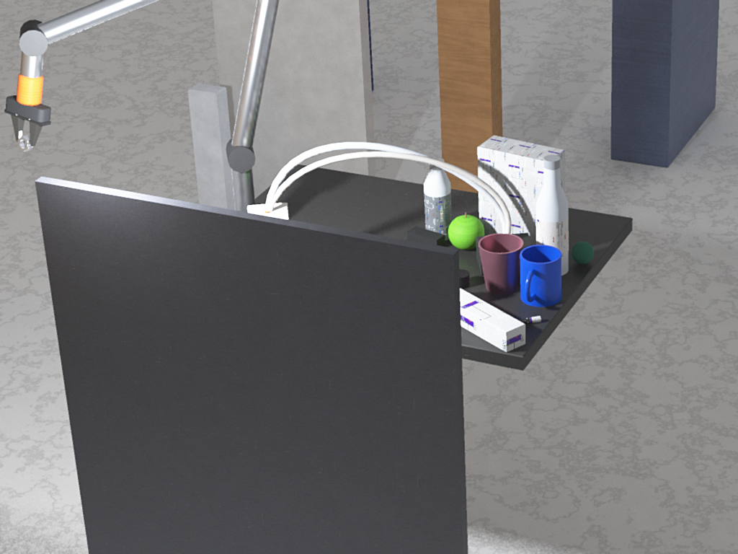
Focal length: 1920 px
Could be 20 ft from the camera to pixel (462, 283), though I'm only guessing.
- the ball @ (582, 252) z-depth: 11.9 ft
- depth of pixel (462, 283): 11.8 ft
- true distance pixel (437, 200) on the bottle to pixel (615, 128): 7.3 ft
